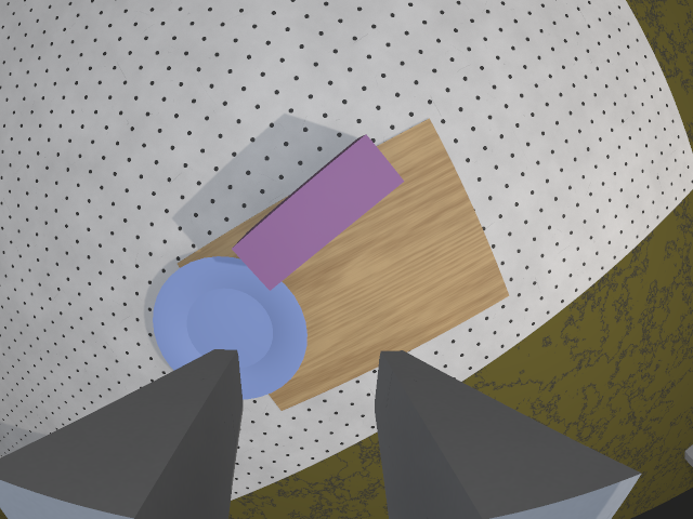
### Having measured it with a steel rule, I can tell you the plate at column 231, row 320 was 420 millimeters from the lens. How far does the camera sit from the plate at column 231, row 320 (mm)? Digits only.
420

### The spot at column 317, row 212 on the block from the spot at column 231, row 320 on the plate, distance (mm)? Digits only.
179

